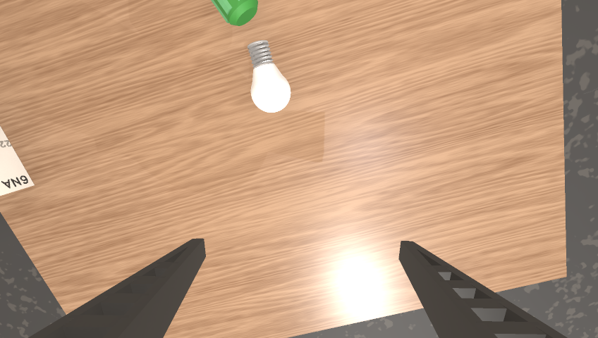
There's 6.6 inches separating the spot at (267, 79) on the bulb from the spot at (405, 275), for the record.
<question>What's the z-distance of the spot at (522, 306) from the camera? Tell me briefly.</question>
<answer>The depth is 7.6 inches.</answer>
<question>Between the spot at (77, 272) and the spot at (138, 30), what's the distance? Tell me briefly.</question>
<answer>Straight line: 7.1 inches.</answer>
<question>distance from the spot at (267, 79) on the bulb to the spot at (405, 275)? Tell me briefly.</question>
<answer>The answer is 6.6 inches.</answer>
